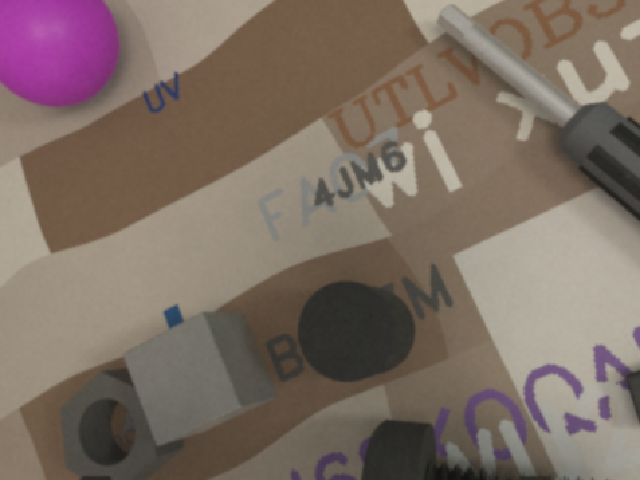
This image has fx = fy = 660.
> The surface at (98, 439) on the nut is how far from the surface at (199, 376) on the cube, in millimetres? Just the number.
55
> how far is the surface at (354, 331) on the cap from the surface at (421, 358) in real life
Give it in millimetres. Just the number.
34
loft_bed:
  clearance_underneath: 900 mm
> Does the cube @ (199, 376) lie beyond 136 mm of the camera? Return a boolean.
True
